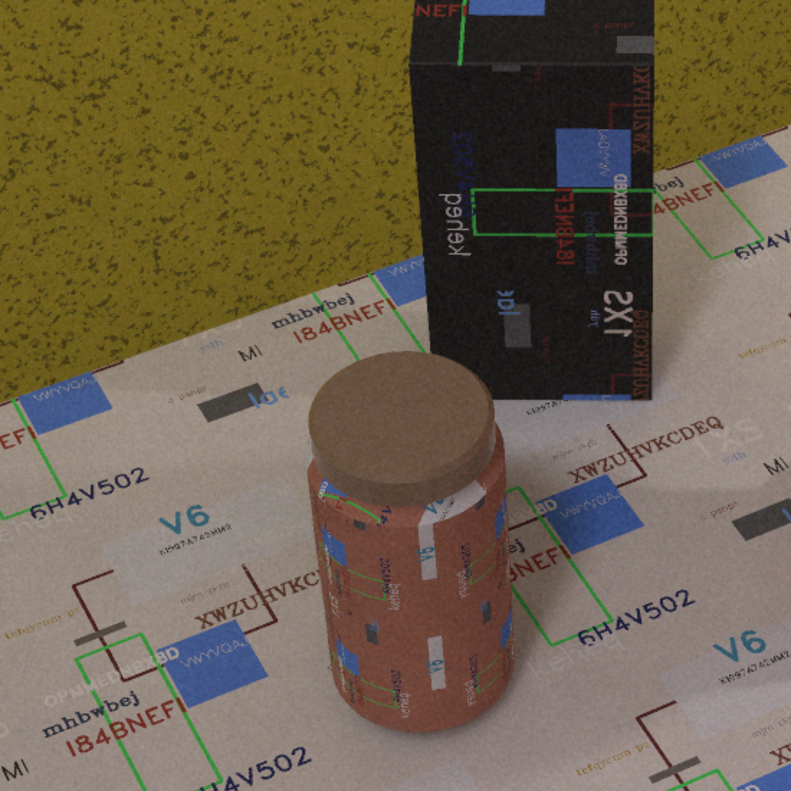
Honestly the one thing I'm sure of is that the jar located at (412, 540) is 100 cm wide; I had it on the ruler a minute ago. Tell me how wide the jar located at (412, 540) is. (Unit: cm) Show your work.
100 cm can't be right, so I'll go by the picture.
Depth ~ 92.2 cm
Opposite edges: (317, 546), (508, 536)
Size in the image = sqrt((508 - 317)**2 + (546 - 536)**2) = 191 px
Focal length ~ 2740 px
Real size = depth * size in the image / focal length = 92.2 * 191 / 2740 = 6.4 cm
